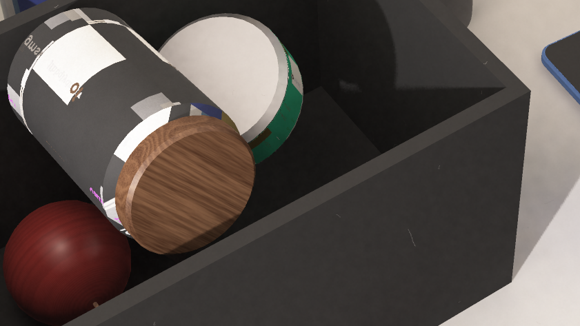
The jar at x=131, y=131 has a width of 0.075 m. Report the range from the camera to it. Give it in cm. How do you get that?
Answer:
Physical size = 7.5 cm, as given
Endpoints: (76, 183), (184, 76)
Size in pixels = √((184 − 76)² + (183 − 76)²) = 152 px
Focal length ≈ 1590 px
Distance = focal length × physical size ÷ size in pixels = 1590 × 7.5 ÷ 152 = 78.5 cm
